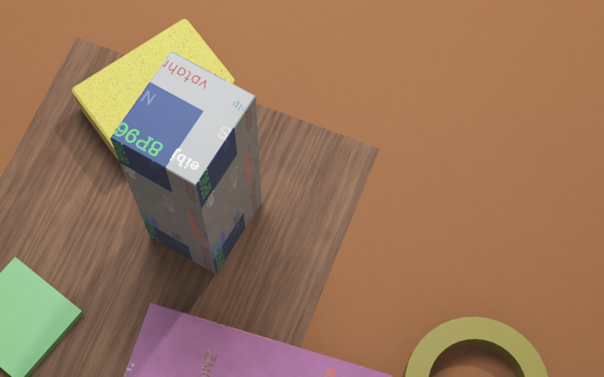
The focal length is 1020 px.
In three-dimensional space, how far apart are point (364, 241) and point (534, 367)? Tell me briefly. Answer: Straight-line distance, point (364, 241) to point (534, 367): 16.8 cm.
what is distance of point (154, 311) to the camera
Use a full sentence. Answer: Seen from the camera, point (154, 311) lies at a depth of 80 cm.
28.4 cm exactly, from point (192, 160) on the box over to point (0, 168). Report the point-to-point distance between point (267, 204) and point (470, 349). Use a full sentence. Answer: A string stretched from point (267, 204) to point (470, 349) would measure 20.2 cm.
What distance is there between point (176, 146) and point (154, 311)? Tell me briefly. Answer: The 3D distance between point (176, 146) and point (154, 311) comes to 20.2 cm.
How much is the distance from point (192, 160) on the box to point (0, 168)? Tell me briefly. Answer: Point (192, 160) on the box and point (0, 168) are 28.4 cm apart.
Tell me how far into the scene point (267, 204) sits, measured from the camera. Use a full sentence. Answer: Seen from the camera, point (267, 204) lies at a depth of 85 cm.
